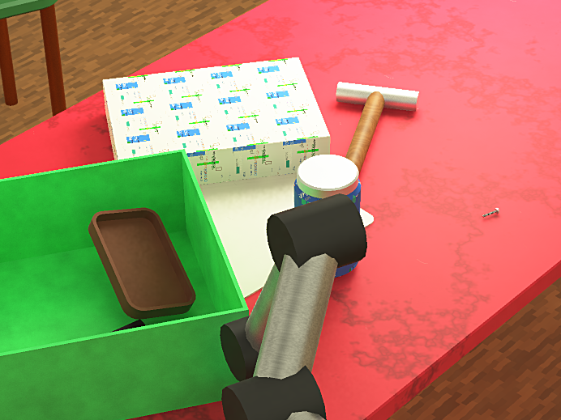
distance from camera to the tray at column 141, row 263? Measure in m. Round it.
1.7m
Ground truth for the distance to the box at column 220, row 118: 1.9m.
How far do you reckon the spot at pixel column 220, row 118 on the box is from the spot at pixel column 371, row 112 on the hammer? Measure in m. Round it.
0.2m
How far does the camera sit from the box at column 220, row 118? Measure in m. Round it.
1.9m
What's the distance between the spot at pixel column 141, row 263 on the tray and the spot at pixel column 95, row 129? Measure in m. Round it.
0.4m
